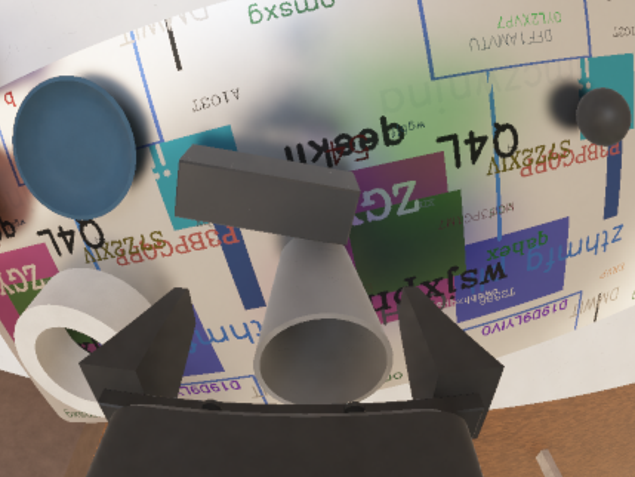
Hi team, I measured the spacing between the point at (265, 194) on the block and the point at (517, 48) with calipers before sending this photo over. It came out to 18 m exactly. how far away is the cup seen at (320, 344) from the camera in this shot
25 centimetres
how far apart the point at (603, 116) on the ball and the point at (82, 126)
32.8 centimetres
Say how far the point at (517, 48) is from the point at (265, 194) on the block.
18 m can't be right. It looks like about 18 centimetres.
